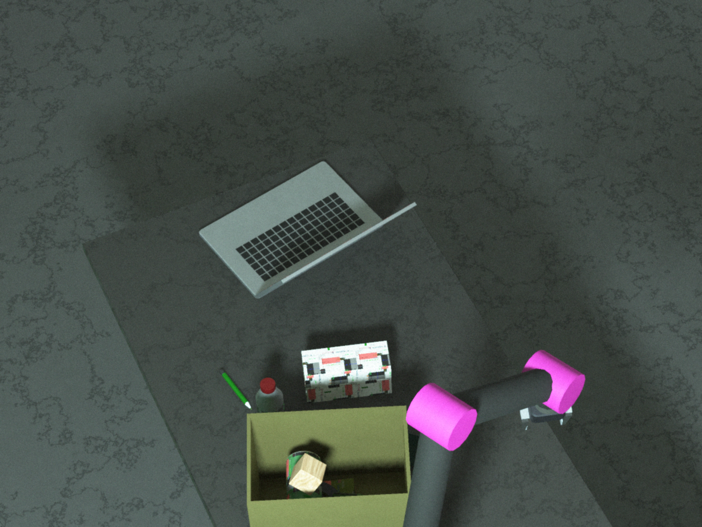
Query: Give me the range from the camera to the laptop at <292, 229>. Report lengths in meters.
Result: Somewhere near 4.24 m.
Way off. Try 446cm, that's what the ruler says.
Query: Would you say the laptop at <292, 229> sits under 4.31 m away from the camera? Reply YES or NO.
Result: NO
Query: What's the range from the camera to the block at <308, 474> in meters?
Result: Depth: 3.79 m.
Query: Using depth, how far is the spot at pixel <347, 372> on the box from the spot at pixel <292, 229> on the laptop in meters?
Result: Straight line: 0.49 m.
